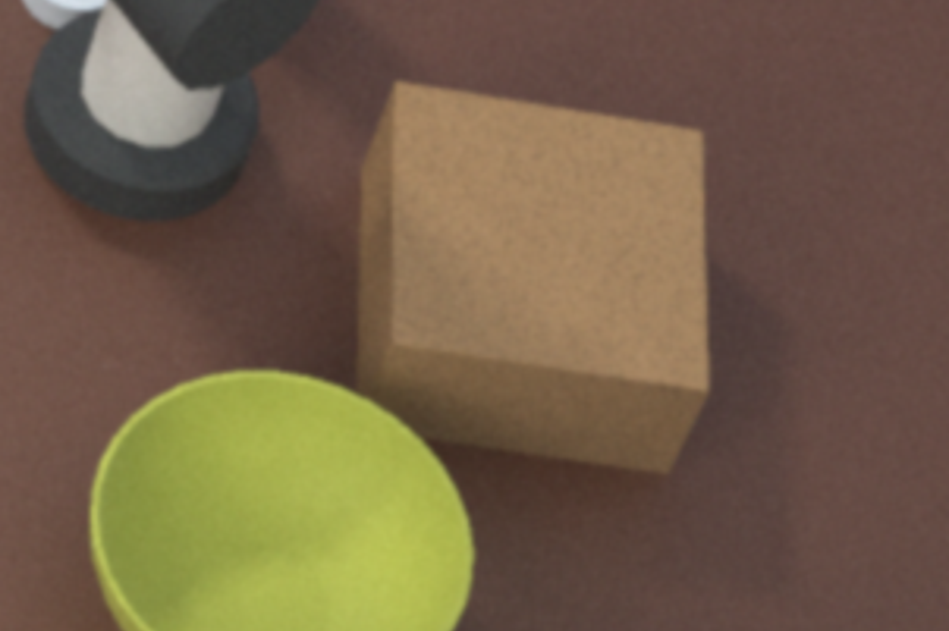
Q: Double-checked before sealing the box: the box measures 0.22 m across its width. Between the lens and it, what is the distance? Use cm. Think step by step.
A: Actual span = 22.0 cm (given)
Edge pixels: (363, 252), (705, 303)
Span in the image = sqrt((705 - 363)^2 + (303 - 252)^2) = 346 px
Focal length: about 5430 px
Distance = focal length * actual span / span in the image = 5430 * 22.0 / 346 = 345.3 cm
